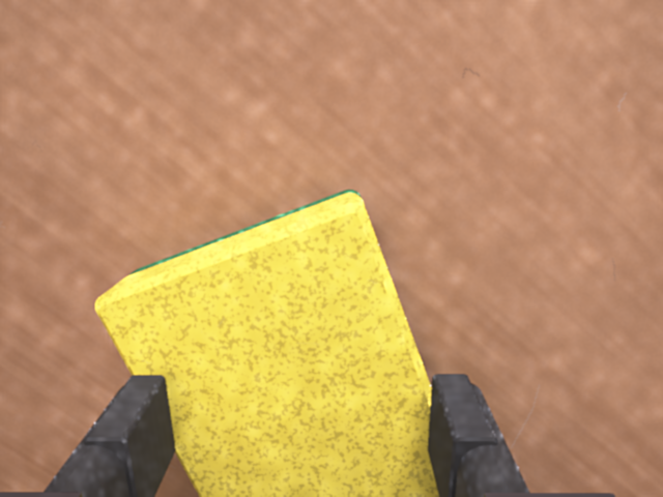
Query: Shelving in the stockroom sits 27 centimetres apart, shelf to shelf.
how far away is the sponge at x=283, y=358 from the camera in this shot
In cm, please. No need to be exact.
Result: 12
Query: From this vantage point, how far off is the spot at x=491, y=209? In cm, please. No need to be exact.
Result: 13
